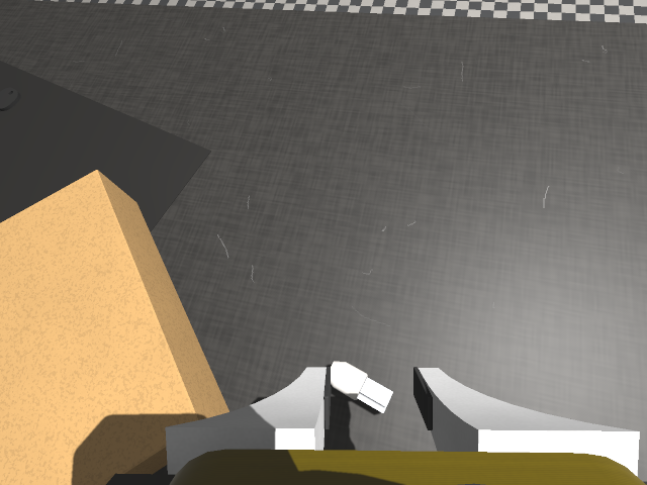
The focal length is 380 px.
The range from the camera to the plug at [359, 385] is 19.3 centimetres.
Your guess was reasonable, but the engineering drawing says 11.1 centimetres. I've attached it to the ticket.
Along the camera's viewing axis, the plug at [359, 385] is 11.1 centimetres out.
